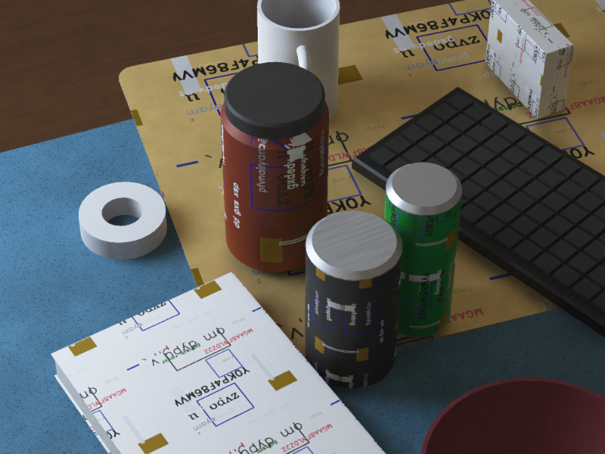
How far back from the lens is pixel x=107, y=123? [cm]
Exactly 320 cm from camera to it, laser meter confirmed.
That's 320 cm.
